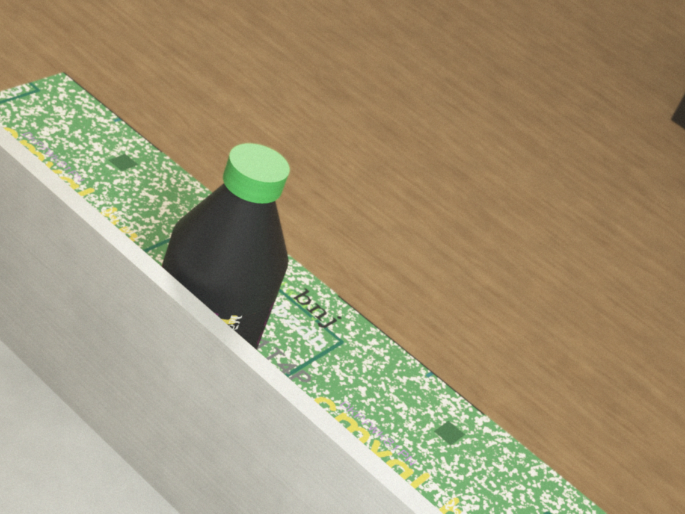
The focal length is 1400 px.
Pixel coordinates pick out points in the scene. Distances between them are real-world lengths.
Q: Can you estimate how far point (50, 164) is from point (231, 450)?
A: 315 mm
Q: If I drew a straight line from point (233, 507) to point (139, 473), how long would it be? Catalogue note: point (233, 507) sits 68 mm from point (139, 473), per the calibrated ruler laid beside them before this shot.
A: 68 mm
